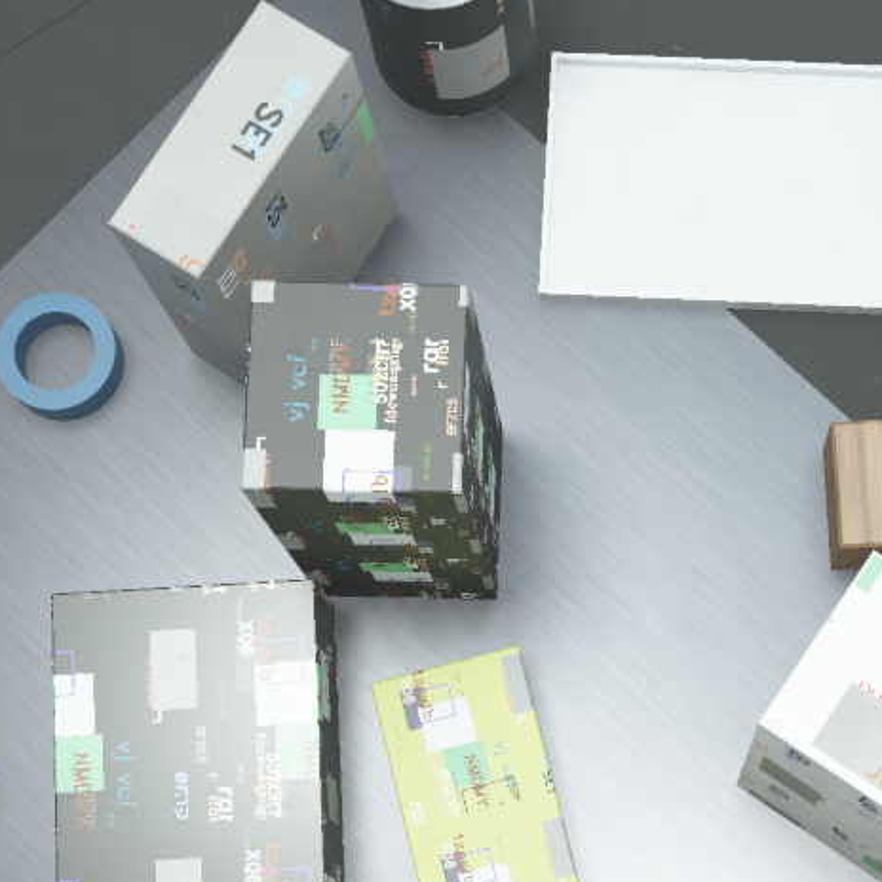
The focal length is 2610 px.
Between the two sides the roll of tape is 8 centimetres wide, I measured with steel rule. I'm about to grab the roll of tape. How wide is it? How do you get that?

Physical size ≈ 8.0 cm (as stated)
Answer: 8.0 cm
